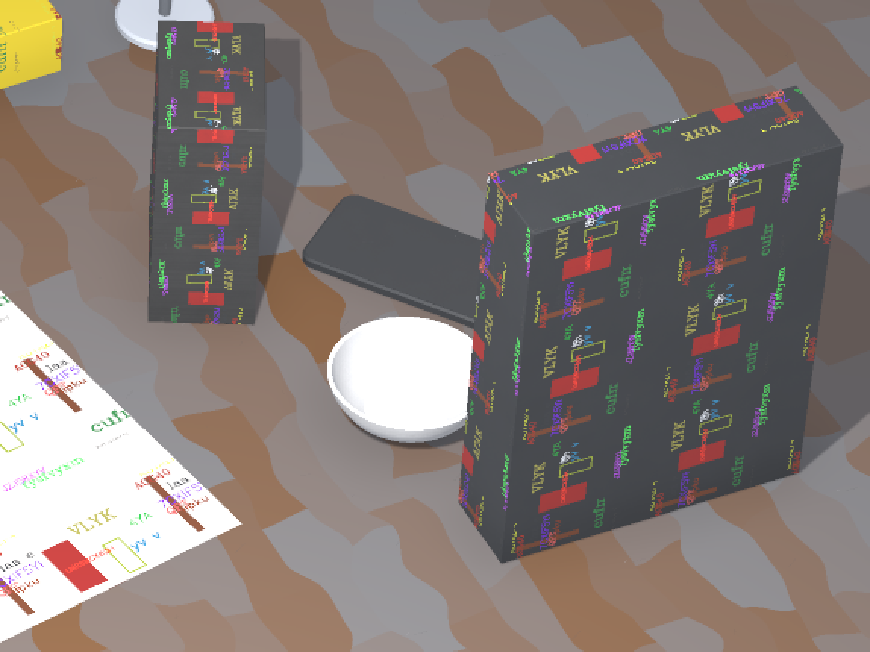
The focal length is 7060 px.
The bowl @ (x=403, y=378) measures 0.09 m across.
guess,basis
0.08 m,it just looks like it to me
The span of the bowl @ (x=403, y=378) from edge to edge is 0.09 m.
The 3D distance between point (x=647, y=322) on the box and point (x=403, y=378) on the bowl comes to 0.25 m.
